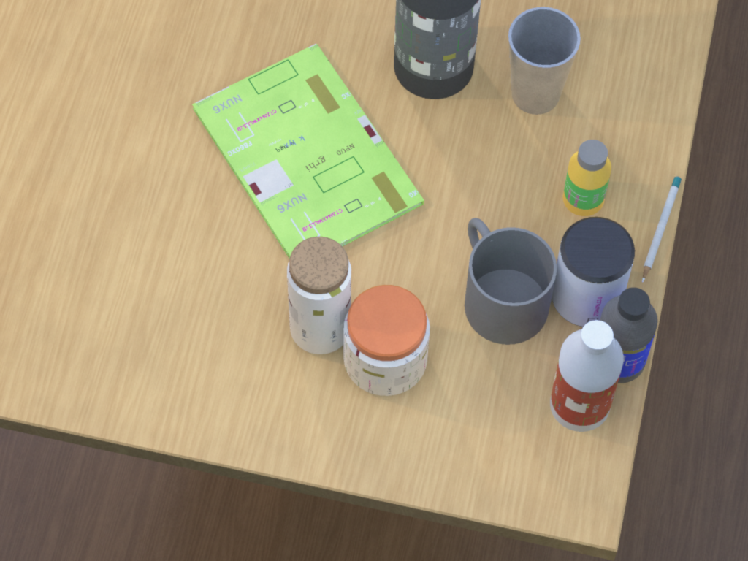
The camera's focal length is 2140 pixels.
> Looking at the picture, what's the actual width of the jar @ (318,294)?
0.06 m
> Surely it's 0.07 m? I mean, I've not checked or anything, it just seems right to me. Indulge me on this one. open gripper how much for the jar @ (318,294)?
0.06 m
